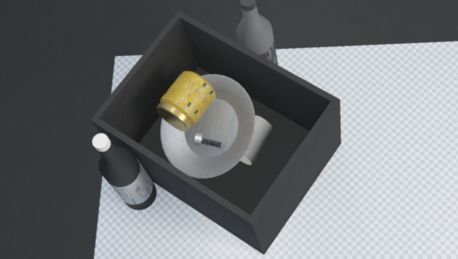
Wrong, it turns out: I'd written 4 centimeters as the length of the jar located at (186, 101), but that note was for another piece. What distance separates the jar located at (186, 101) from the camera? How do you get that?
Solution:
Real span ≈ 12.0 cm
Edge pixels: (168, 123), (203, 79)
Span in the image = sqrt((203 - 168)^2 + (123 - 79)^2) = 56 px
Focal length ≈ 760 px
Distance = focal length * real span / span in the image = 760 * 12.0 / 56 = 162.9 cm
